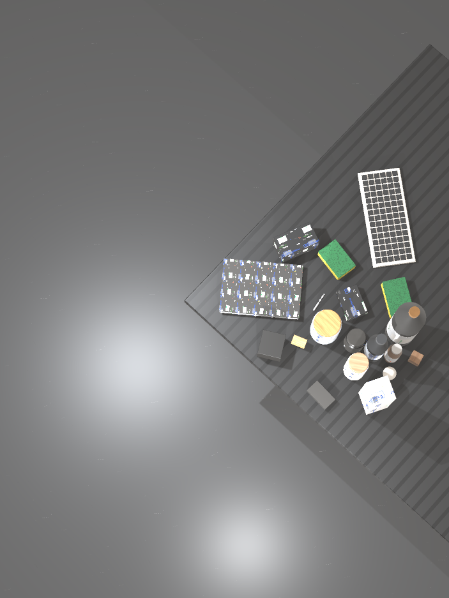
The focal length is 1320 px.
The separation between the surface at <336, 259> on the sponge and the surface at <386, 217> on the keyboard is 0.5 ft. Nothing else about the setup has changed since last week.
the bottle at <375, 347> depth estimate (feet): 9.1
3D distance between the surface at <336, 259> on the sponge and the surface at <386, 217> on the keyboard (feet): 0.5
